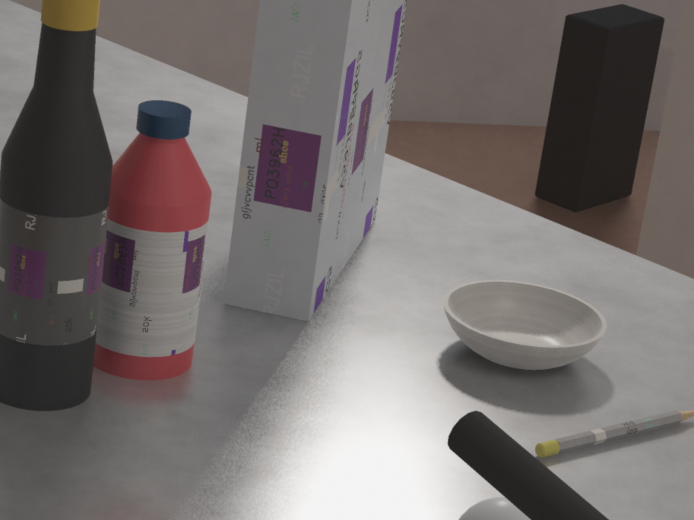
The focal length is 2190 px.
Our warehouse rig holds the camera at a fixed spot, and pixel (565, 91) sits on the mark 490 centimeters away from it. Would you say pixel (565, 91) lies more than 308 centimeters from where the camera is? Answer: Yes.
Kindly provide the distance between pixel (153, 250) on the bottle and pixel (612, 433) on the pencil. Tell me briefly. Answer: Straight line: 32.8 centimeters.
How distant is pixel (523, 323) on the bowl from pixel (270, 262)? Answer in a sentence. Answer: It comes to 19.5 centimeters.
